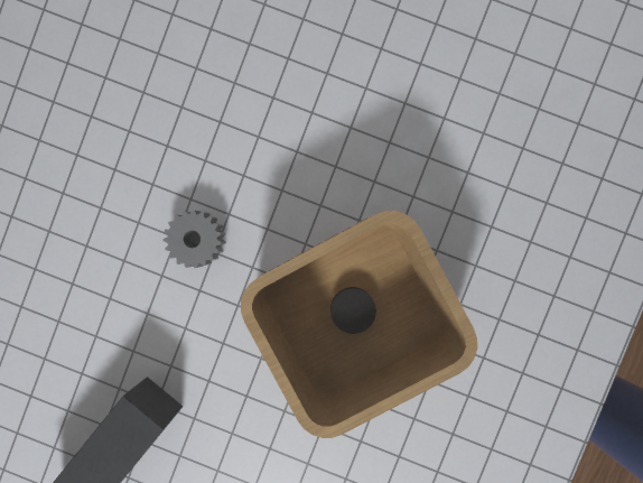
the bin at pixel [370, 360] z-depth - 412 millimetres.
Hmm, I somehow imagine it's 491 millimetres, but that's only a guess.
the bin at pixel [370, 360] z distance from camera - 412 millimetres.
